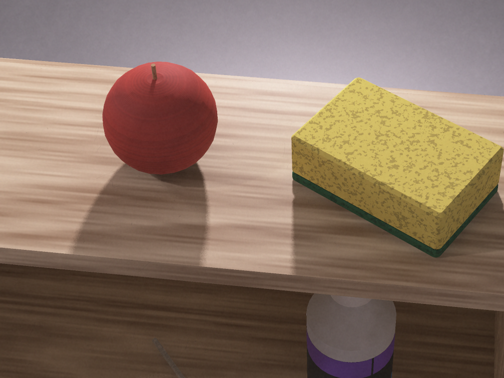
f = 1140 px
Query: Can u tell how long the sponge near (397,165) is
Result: 11.2 cm.
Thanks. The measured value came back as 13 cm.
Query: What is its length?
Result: 13 cm.
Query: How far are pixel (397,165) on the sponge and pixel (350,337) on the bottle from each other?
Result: 17.3 cm.
